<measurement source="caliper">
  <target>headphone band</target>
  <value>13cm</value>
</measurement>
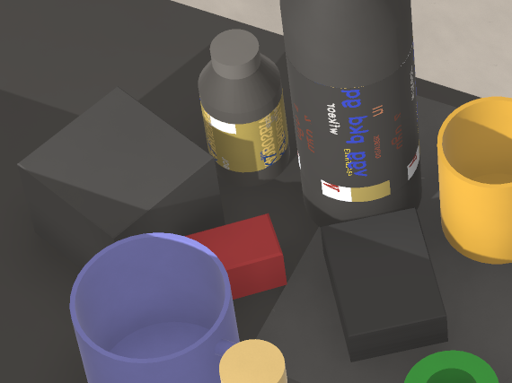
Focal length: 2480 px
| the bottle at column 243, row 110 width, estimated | 5cm |
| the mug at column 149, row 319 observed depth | 151cm |
